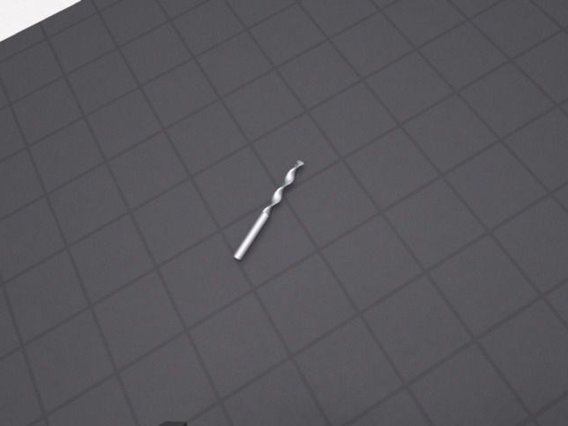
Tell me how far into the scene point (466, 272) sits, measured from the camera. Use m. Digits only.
0.204
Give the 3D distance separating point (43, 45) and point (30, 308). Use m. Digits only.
0.156
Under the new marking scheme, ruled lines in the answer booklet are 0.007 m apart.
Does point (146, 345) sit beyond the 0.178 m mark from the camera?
yes
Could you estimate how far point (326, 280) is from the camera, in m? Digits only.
0.212
